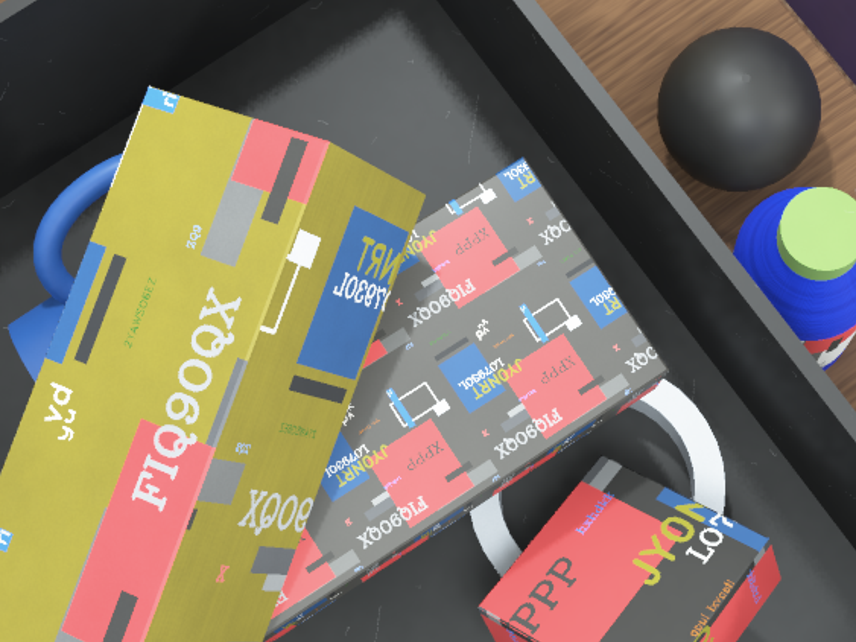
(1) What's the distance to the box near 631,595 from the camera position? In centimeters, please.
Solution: 58.5 centimeters
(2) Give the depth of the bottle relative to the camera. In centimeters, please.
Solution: 56.6 centimeters
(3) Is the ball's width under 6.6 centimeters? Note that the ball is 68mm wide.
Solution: no
